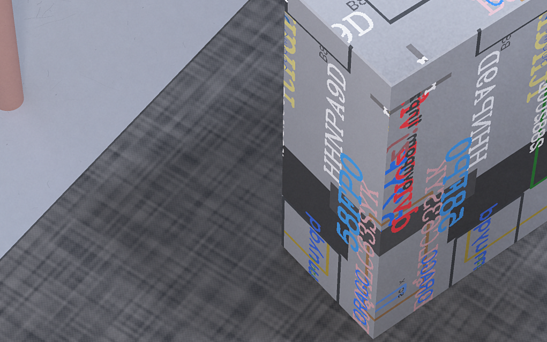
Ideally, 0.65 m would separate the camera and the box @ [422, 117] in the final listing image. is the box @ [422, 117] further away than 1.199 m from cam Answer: no
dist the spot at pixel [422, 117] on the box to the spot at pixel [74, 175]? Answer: Close to 1.241 m.
